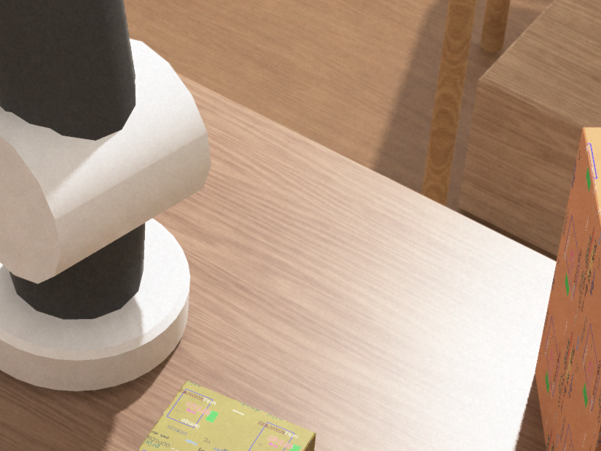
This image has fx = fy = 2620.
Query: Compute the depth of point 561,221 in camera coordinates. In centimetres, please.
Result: About 288 cm.
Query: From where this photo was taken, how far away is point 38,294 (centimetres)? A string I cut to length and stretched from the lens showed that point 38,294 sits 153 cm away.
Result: 153 cm.
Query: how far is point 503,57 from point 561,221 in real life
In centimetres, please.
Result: About 19 cm.
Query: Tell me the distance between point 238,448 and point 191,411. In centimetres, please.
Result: About 4 cm.
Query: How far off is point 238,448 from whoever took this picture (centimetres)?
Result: About 148 cm.
